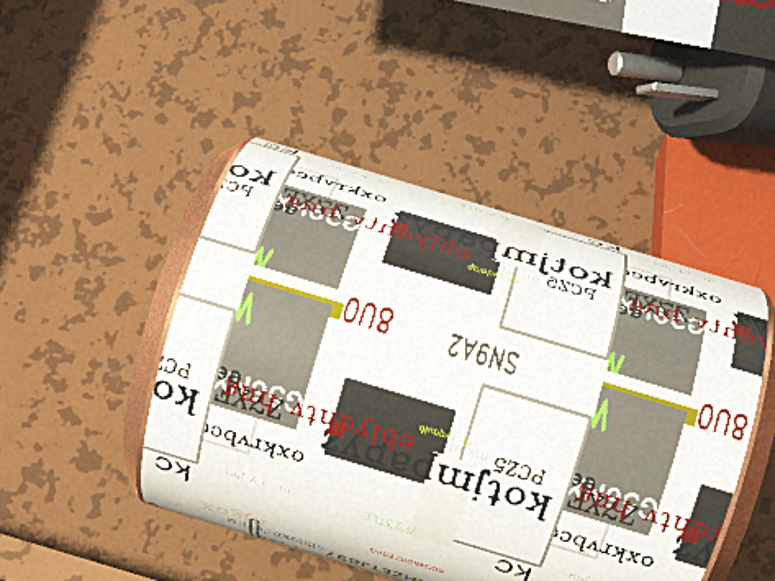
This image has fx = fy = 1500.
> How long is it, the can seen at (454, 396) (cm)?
10.9
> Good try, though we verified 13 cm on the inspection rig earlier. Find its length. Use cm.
13
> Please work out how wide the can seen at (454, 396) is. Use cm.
8.4
